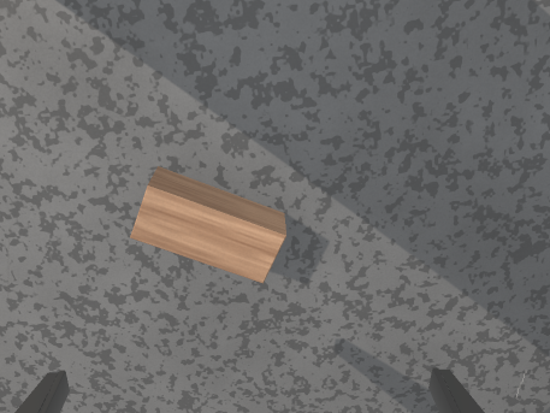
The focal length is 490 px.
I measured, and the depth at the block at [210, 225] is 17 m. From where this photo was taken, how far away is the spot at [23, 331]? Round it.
22 cm
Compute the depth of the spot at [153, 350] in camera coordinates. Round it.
22 cm
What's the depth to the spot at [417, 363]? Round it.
23 cm
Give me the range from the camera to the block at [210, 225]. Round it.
Roughly 17 cm. The 17 m figure must have the wrong number or unit.
